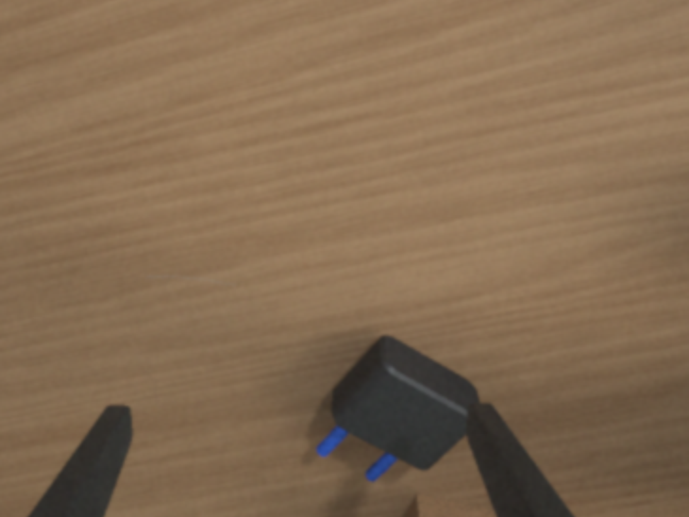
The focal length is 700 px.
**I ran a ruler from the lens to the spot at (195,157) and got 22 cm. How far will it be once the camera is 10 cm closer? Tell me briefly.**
That would be 12 cm.

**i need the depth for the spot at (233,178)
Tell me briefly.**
Depth: 22.4 cm.

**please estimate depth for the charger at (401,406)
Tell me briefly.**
Depth: 24.5 cm.

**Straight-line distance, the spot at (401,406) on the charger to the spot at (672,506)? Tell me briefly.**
I get 13.8 cm.

